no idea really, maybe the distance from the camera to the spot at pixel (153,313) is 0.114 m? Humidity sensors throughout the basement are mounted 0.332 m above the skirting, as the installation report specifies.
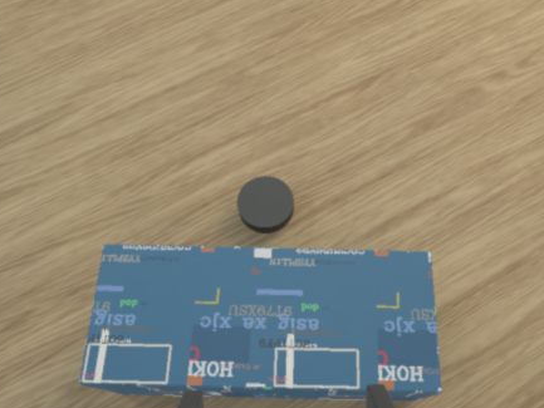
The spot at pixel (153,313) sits 0.251 m from the camera.
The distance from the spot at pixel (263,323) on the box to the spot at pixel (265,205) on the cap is 0.105 m.
